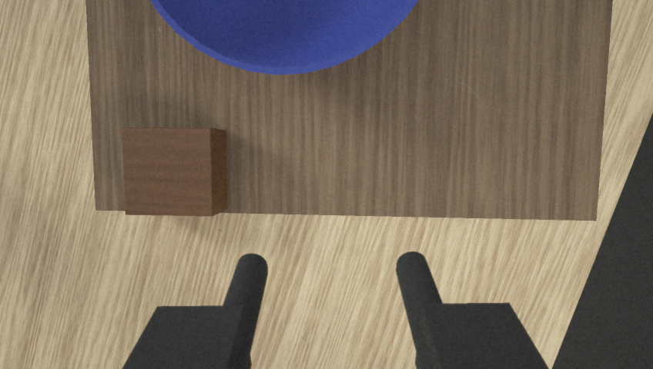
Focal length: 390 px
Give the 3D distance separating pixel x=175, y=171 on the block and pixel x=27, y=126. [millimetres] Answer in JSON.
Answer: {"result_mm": 108}
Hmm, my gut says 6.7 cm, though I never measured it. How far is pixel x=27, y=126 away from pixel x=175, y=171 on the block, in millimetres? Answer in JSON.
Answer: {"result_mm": 108}
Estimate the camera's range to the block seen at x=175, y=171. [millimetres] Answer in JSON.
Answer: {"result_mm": 202}
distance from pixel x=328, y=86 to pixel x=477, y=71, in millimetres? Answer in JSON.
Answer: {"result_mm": 81}
